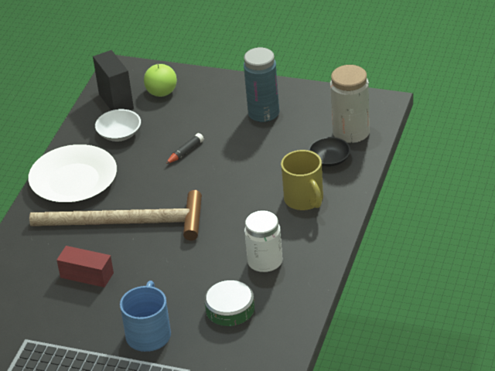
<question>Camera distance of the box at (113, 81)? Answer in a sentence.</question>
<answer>Seen from the camera, the box at (113, 81) lies at a depth of 10.6 ft.</answer>
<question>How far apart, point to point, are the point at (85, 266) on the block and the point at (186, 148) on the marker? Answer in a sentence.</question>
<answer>The straight-line distance between the point at (85, 266) on the block and the point at (186, 148) on the marker is 1.3 ft.</answer>
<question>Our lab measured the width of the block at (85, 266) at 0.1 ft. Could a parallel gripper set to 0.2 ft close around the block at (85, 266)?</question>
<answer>yes</answer>
